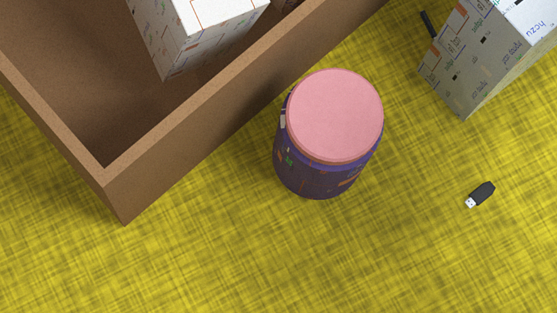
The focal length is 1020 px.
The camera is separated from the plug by 85.8 cm.
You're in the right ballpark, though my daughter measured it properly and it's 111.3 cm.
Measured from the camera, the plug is 111.3 cm away.
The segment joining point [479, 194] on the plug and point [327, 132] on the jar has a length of 25.5 cm.
